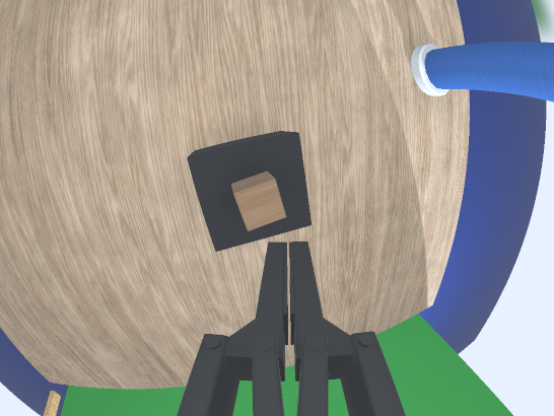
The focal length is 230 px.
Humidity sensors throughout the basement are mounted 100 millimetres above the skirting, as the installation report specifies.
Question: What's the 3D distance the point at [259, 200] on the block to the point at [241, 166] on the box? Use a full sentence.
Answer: The Euclidean distance from the point at [259, 200] on the block to the point at [241, 166] on the box measures 42 millimetres.

